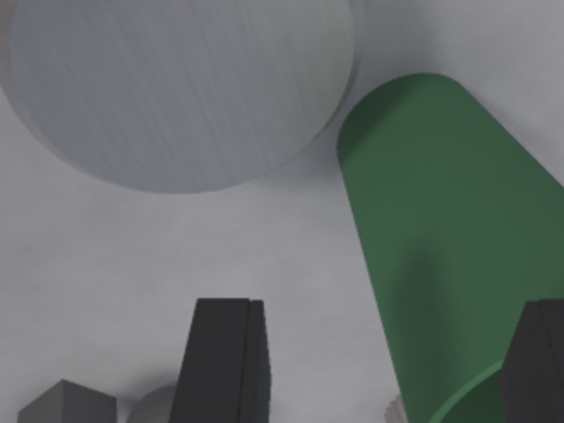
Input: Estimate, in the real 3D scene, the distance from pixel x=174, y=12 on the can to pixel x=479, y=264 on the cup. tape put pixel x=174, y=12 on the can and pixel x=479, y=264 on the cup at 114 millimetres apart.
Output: 114 millimetres
